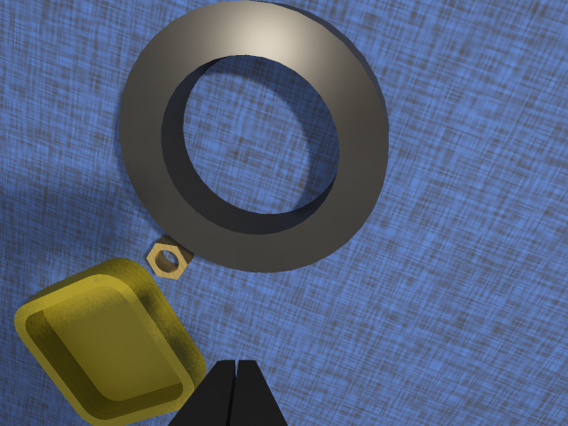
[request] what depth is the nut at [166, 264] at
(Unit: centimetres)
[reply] 25.8
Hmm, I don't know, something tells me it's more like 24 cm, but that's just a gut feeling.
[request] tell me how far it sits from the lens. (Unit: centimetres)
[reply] 25.8
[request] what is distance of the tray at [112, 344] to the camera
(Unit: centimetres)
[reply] 28.9
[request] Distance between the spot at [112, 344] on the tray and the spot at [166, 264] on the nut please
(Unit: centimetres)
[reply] 7
